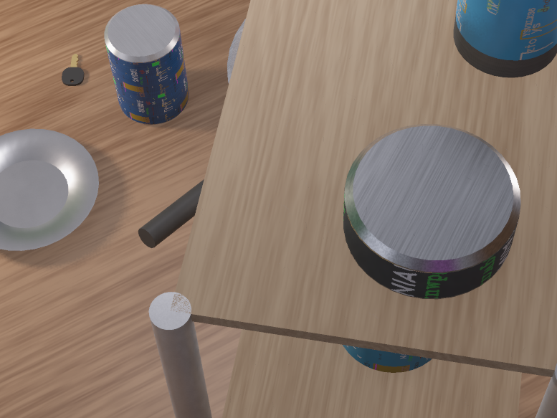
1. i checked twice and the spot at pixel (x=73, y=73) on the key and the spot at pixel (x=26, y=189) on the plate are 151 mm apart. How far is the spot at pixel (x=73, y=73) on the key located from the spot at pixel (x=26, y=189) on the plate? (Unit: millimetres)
151
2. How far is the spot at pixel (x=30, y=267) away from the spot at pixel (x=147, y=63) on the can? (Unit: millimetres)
227
